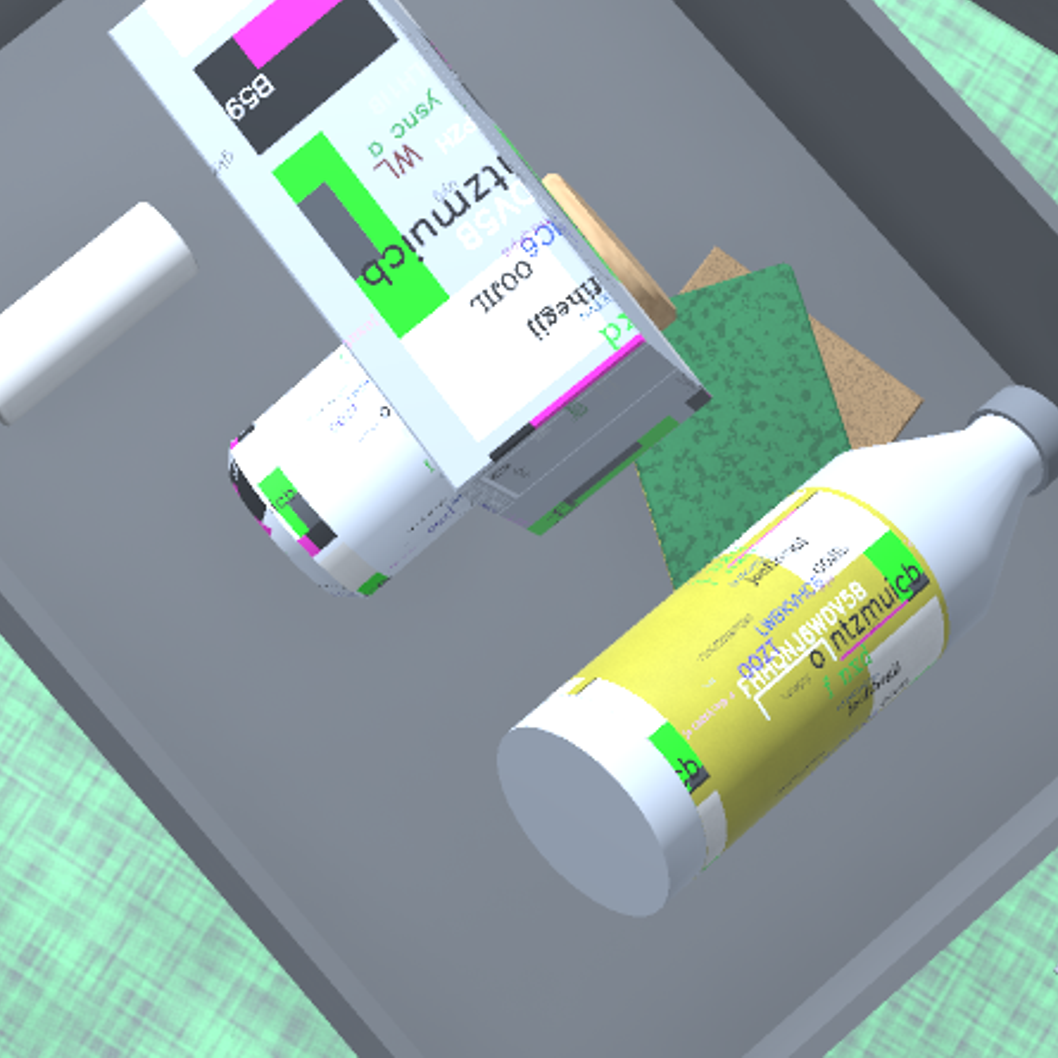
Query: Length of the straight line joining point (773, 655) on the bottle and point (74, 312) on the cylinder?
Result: around 0.257 m
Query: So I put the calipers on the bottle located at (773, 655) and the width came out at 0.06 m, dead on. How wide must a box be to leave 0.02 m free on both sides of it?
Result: 0.1 m
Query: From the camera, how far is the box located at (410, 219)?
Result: around 0.927 m
